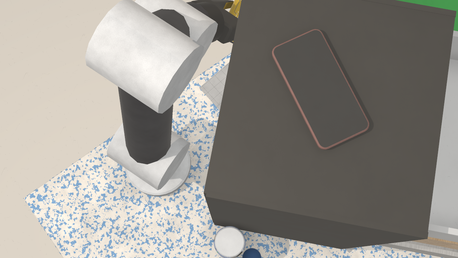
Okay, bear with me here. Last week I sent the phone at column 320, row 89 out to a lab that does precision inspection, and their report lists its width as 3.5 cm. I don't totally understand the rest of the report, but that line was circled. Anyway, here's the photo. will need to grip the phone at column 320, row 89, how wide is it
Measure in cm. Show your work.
True size = 3.5 cm (from the question)
Answer: 3.5 cm
